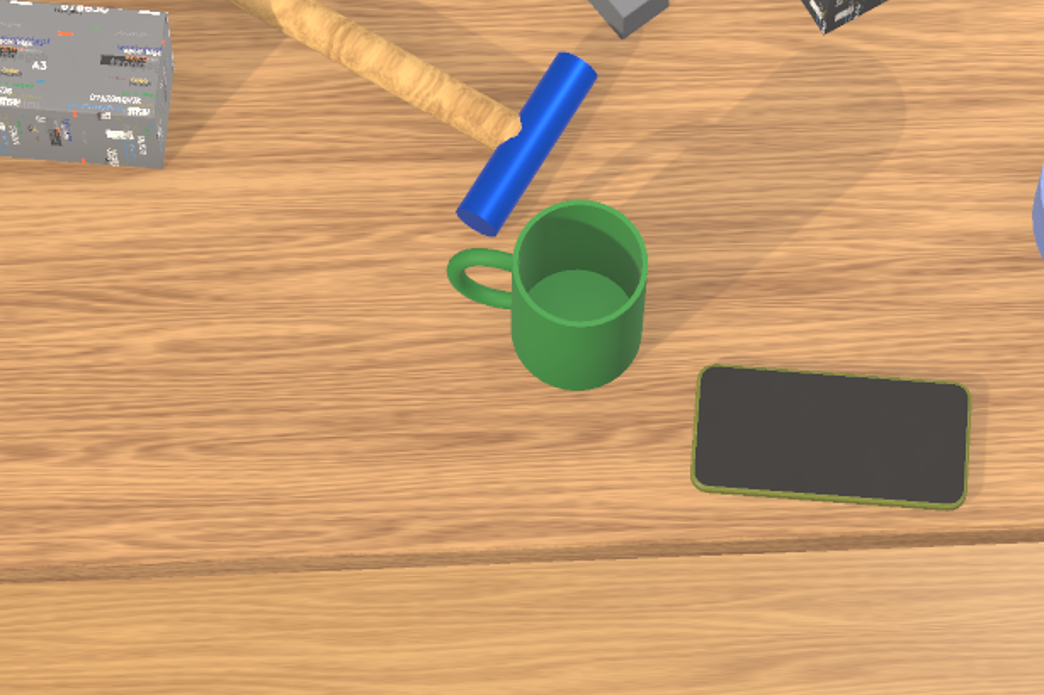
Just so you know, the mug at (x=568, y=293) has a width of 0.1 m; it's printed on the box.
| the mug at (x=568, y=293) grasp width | 0.1 m |
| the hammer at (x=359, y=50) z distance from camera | 3.2 m |
